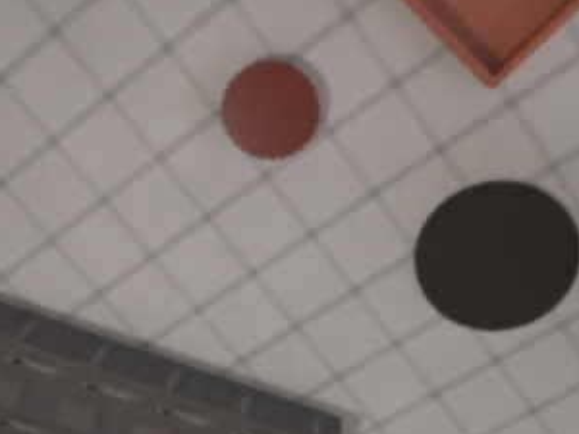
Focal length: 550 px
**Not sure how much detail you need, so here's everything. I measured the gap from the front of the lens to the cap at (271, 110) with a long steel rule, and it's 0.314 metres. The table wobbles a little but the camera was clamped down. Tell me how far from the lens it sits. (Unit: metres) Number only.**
0.314

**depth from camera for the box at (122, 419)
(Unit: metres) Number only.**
0.374

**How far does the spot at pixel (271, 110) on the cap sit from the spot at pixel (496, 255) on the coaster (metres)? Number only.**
0.166

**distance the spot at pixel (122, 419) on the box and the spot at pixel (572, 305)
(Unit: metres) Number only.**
0.301

